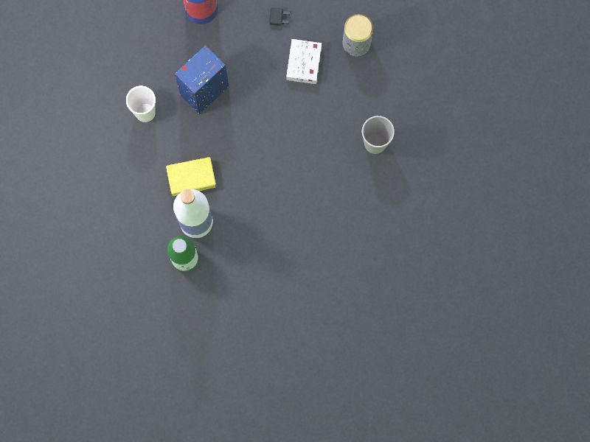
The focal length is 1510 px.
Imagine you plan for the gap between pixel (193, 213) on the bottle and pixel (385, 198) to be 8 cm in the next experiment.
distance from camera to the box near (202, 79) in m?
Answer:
3.34 meters.
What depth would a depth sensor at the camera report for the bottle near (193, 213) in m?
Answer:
3.25 meters.
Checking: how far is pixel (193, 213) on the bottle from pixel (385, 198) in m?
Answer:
0.49 meters.
